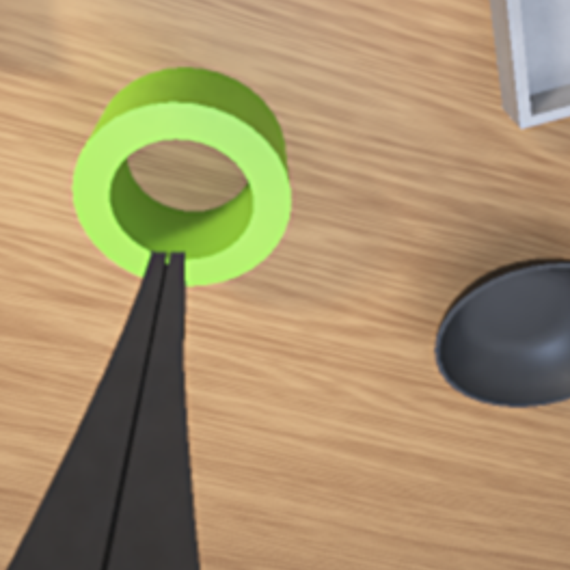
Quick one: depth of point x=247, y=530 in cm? 60.2 cm
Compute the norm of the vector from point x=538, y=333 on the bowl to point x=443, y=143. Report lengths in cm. 17 cm
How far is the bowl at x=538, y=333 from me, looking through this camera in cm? 43 cm
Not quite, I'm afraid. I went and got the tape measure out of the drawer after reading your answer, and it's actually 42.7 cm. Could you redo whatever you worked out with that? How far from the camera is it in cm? 42.7 cm
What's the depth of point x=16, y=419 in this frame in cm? 48.4 cm
